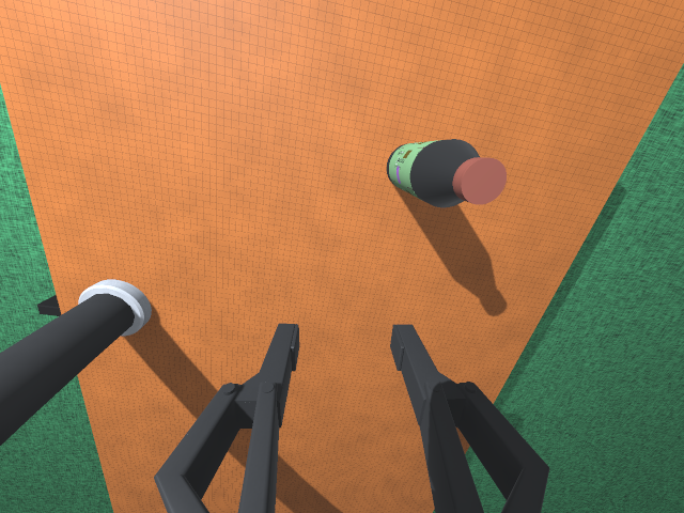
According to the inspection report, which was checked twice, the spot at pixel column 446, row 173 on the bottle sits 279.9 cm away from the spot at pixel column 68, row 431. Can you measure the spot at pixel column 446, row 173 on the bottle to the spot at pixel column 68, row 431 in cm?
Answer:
279.9
